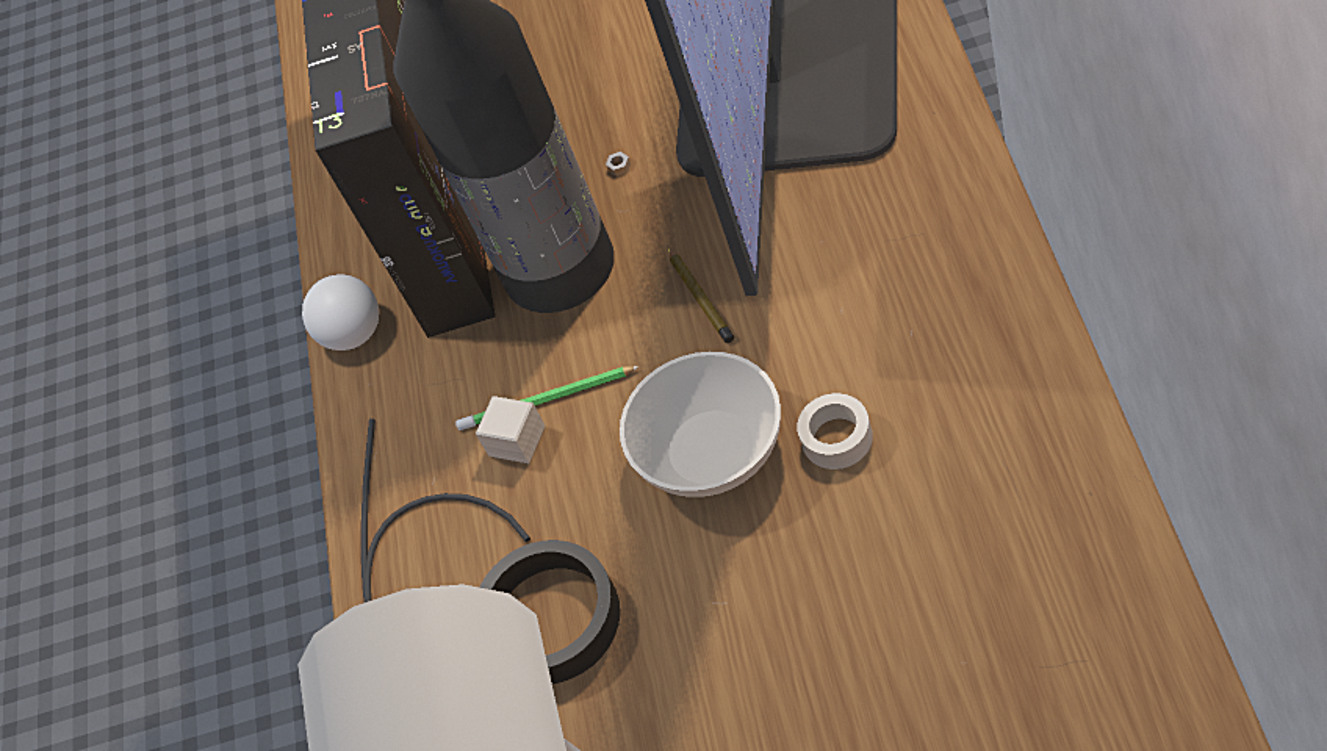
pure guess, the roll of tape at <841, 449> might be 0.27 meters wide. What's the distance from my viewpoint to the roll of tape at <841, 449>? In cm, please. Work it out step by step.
Physical span ~ 4.7 cm
Edge pixels: (801, 440), (869, 421)
Apparent span = sqrt((869 - 801)**2 + (440 - 421)**2) = 71 px
Focal length ~ 1790 px
Distance = focal length * physical span / apparent span = 1790 * 4.7 / 71 = 118.5 cm
